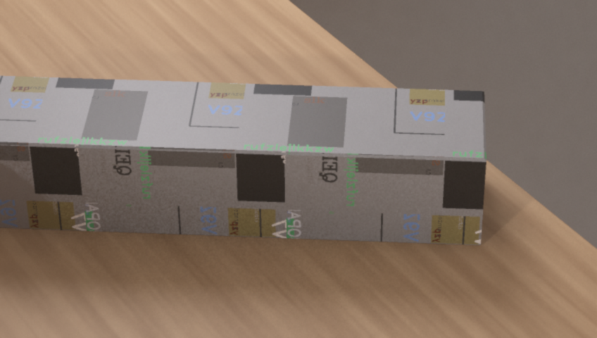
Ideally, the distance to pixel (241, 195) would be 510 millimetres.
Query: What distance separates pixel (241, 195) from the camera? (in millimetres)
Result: 598
